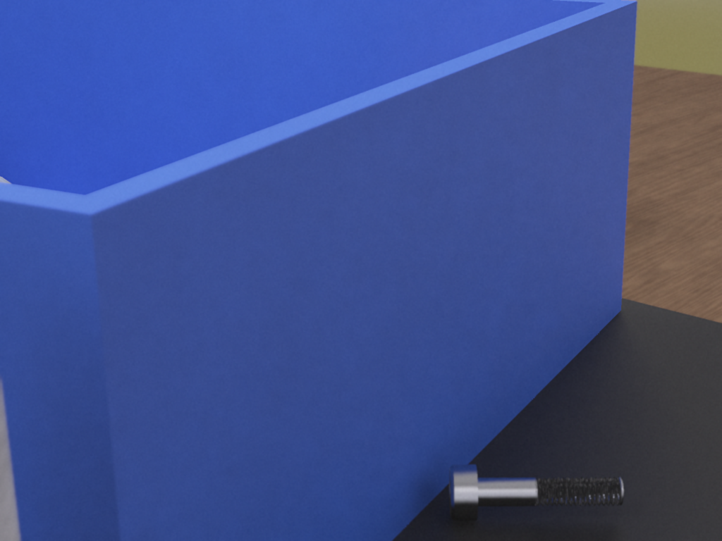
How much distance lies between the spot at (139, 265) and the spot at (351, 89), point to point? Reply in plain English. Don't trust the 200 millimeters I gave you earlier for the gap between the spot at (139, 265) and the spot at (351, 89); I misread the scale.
Close to 303 millimeters.

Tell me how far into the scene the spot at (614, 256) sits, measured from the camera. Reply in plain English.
Maybe 484 millimeters.

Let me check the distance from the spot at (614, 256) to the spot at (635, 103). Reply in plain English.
Close to 4249 millimeters.

